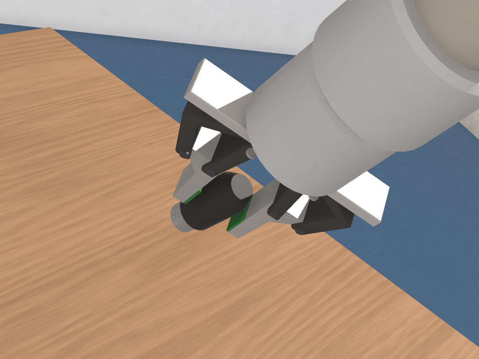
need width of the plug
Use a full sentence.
Measured across, the plug comes to 1.9 centimeters.
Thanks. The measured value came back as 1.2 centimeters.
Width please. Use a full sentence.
In reality, the plug is 1.2 centimeters wide.
